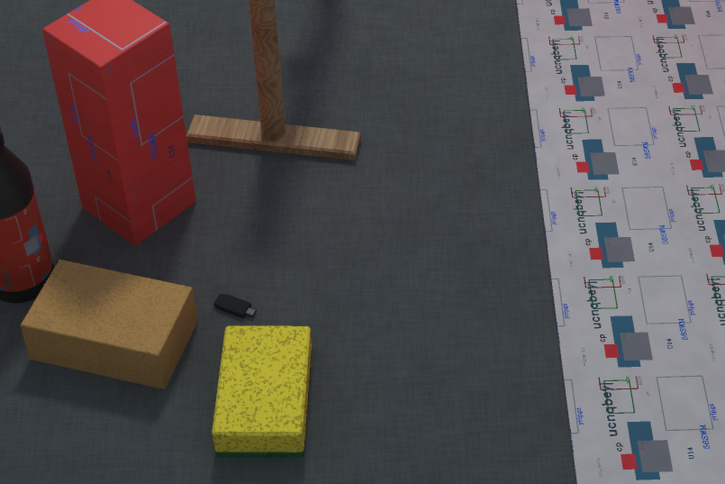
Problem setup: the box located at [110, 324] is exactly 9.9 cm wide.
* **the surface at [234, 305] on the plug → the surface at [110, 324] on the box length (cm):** 13.2
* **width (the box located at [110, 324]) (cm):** 9.9
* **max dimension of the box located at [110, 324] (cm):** 15
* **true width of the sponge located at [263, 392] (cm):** 8.3
